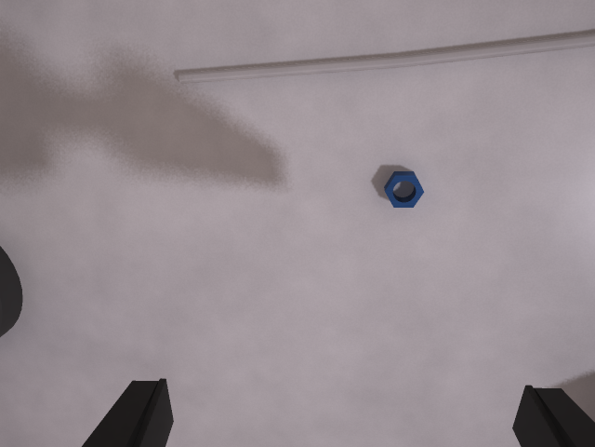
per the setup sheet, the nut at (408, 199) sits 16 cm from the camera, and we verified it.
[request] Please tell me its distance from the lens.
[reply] 16 cm
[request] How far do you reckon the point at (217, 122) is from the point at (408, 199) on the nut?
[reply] around 7.5 cm
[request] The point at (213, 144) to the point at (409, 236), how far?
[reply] around 8.2 cm
